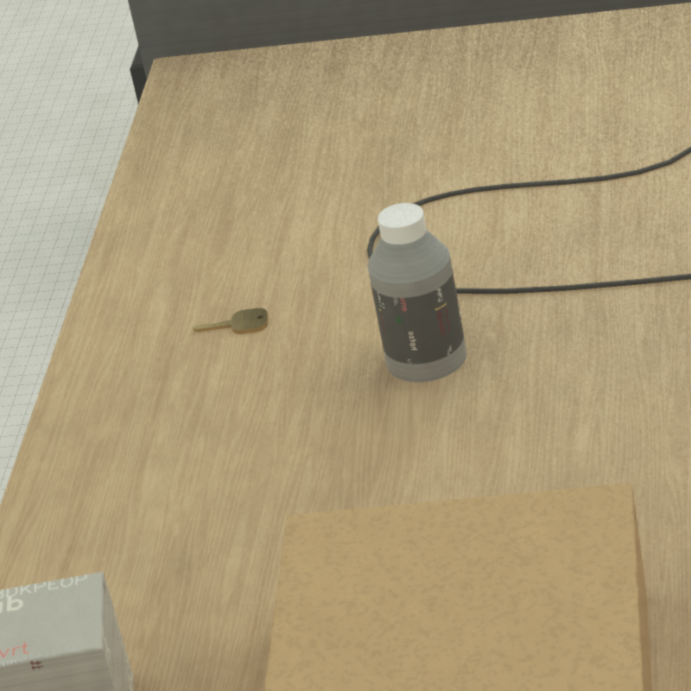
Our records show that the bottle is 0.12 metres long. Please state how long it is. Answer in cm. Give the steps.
Actual size = 12.0 cm, as given
So the length is 12.0 cm.
